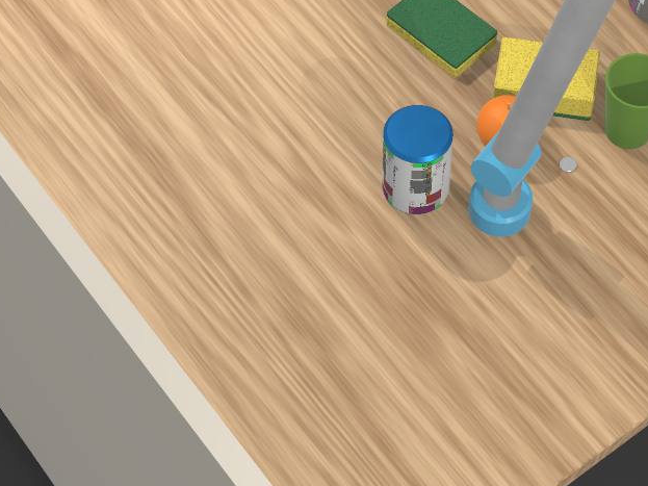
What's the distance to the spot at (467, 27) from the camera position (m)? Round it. I'd estimate 1.9 metres.
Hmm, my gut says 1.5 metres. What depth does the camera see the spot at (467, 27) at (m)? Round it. I'd estimate 1.9 metres.
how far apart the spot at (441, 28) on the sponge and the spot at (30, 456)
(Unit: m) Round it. Close to 0.9 metres.
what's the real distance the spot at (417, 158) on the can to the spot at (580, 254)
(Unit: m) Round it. Around 0.2 metres.
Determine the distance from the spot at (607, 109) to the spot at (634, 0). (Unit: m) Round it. Looks like 0.2 metres.
